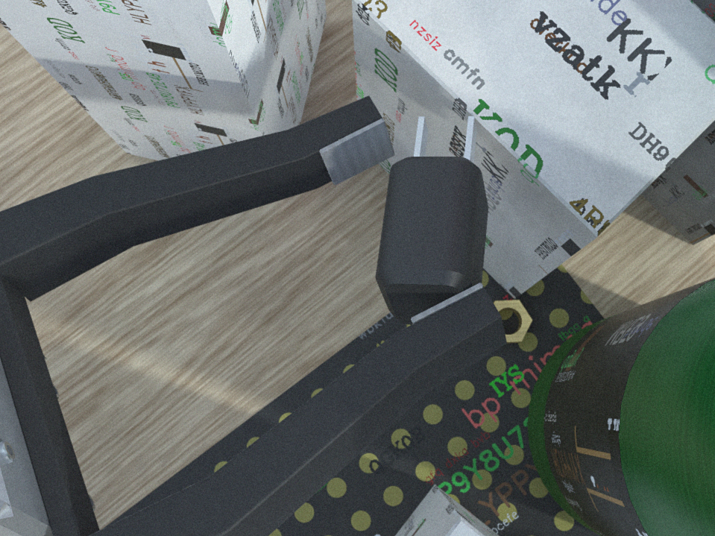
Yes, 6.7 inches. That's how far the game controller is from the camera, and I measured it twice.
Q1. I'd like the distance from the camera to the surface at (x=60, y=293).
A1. 16.7 inches or so.

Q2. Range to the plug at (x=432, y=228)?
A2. The depth is 9.6 inches.

